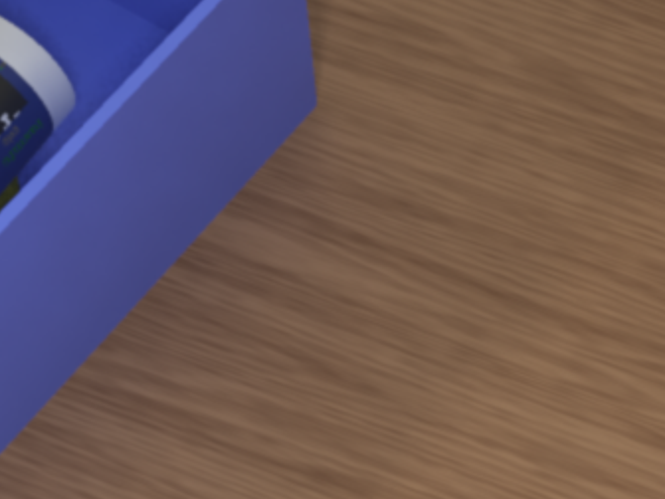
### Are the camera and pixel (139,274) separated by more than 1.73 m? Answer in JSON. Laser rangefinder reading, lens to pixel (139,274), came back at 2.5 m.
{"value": true}

